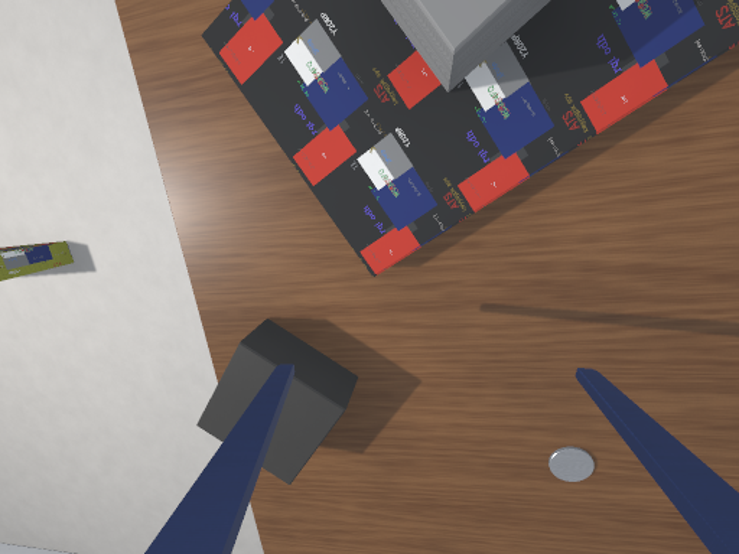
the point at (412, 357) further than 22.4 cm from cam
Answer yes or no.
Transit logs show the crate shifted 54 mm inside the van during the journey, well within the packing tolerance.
No
